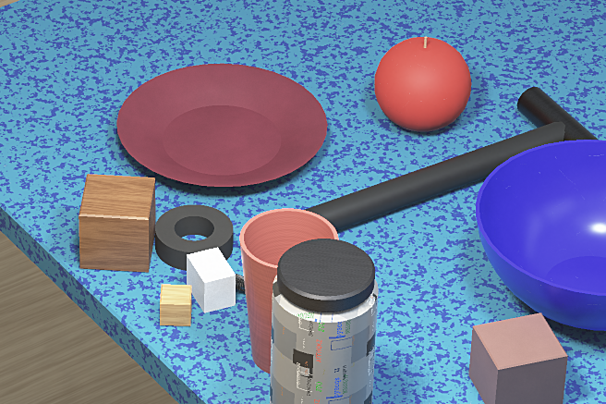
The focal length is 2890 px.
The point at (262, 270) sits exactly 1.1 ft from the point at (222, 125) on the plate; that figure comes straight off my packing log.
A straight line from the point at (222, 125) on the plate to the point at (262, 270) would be 1.1 ft long.
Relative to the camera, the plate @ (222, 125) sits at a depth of 7.9 ft.
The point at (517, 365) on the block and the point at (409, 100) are 1.1 ft apart.
